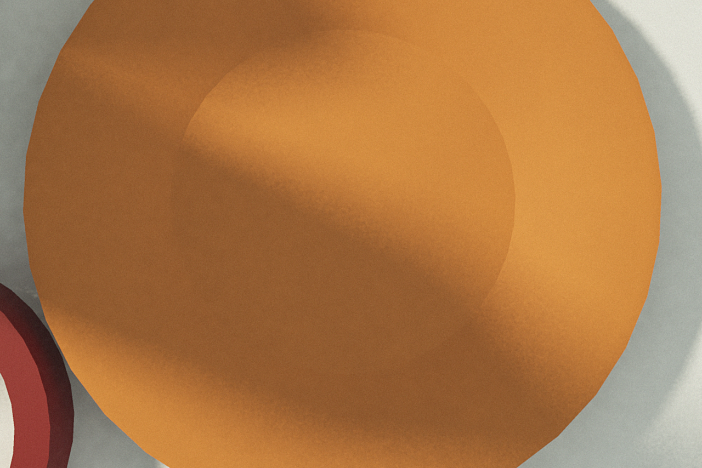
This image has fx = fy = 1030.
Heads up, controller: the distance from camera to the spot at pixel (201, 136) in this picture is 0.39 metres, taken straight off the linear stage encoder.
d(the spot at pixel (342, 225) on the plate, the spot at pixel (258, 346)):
0.056 metres
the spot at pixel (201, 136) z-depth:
0.39 metres
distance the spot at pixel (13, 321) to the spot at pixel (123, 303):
0.039 metres
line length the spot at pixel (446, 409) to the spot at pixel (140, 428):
0.112 metres
